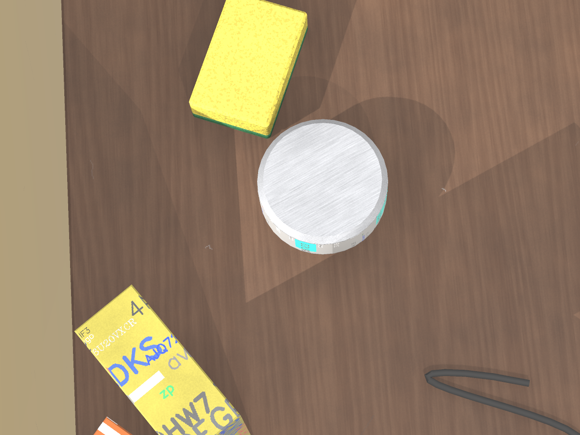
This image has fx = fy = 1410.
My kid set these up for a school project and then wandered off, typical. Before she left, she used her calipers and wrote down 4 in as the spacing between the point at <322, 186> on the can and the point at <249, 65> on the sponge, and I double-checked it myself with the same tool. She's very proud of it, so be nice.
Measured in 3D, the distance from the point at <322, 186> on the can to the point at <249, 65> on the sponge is 4 in.
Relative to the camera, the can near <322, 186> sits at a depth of 36 in.
